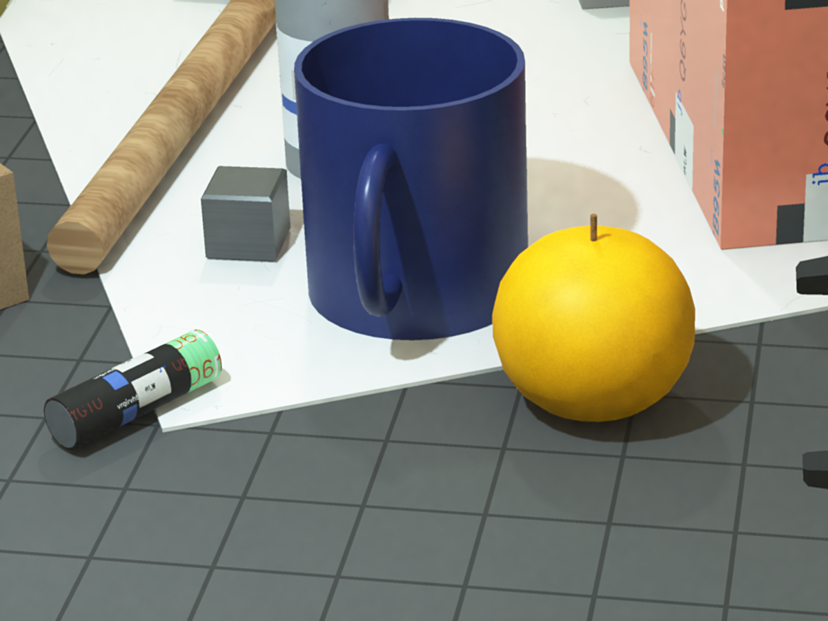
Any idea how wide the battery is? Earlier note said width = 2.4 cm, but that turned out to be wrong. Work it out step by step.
Distance ~ 95.0 cm
Opposite edges: (121, 364), (145, 413)
Span in pixels = sqrt((145 - 121)**2 + (413 - 364)**2) = 55 px
Focal length ~ 2530 px
Actual span = distance * span in pixels / focal length = 95.0 * 55 / 2530 = 2.1 cm
